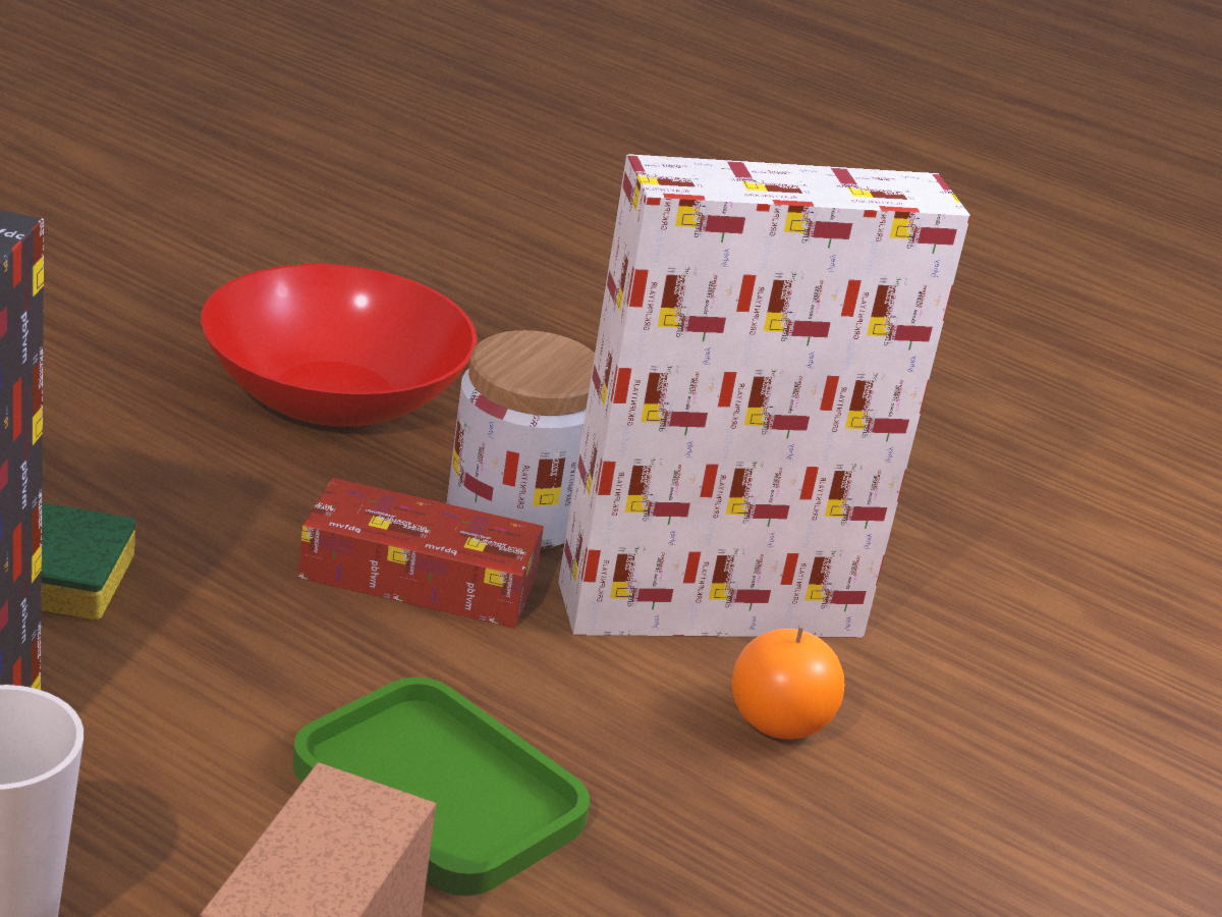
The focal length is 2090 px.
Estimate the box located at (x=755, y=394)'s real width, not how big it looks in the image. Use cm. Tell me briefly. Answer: 18.5 centimeters or so.
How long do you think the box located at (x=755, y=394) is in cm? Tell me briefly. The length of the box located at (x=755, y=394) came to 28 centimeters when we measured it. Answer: 28 centimeters.
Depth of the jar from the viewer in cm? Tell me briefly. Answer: 121.1 centimeters.
